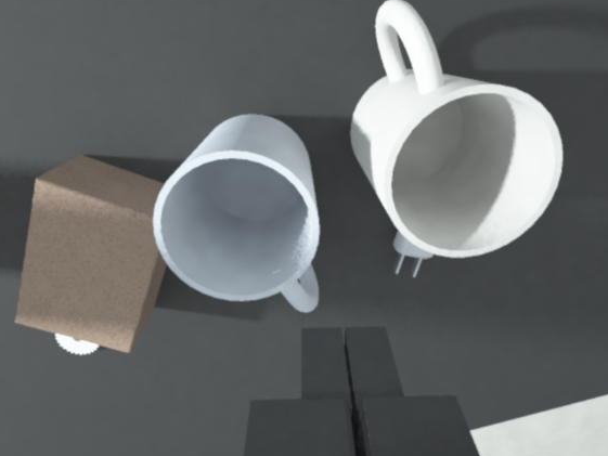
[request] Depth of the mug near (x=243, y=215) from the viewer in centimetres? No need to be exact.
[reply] 27 cm.
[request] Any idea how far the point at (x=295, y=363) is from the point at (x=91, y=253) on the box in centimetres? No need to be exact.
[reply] 18 cm.
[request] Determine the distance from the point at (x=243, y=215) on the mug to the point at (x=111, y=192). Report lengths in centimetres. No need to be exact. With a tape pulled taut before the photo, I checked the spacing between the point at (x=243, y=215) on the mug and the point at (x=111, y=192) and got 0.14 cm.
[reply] It looks closer to 8 cm, so I'd double-check that 0.14 cm.
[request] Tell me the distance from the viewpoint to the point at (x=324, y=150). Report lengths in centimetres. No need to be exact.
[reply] 26 cm.
